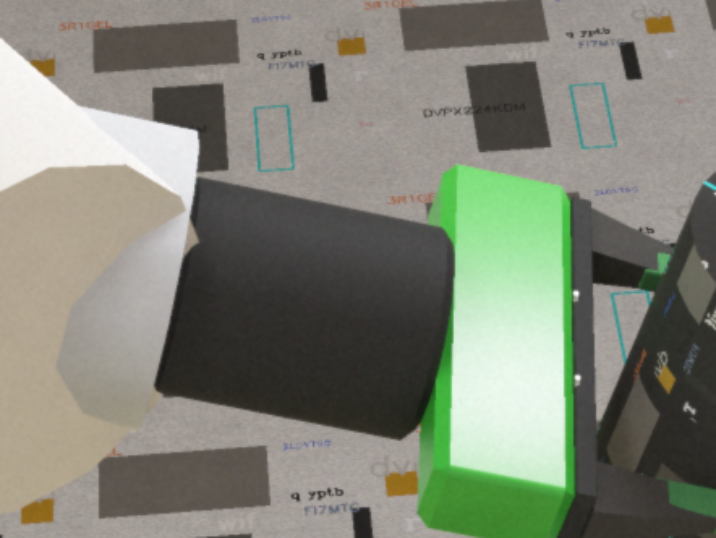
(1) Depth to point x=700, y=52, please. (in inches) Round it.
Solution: Looks like 103 inches.
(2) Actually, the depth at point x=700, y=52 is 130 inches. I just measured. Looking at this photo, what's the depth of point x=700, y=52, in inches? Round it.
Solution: That's 130 inches.
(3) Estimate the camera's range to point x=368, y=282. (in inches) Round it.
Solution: The camera is 42 inches from point x=368, y=282.
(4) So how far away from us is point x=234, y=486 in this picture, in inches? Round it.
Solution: Depth: 112 inches.
